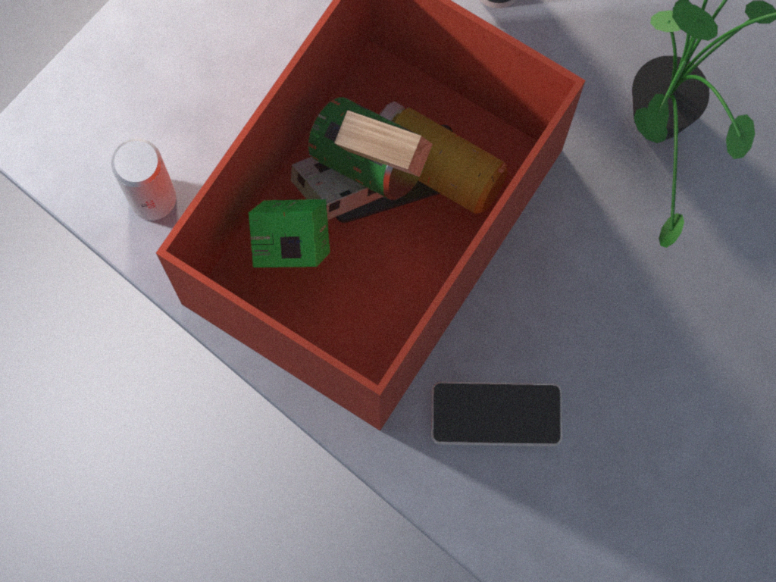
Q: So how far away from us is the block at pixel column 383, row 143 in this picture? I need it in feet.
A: 5.5 feet.
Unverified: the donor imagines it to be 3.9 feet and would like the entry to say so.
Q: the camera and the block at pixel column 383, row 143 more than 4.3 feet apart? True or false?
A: True.
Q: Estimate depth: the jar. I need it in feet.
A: 5.8 feet.
